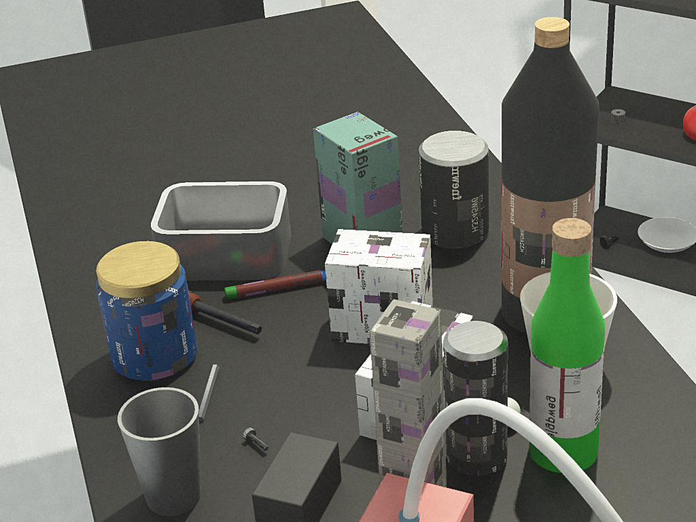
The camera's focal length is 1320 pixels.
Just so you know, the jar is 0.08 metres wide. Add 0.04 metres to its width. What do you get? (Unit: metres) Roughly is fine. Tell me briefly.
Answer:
That would be 0.12 metres.
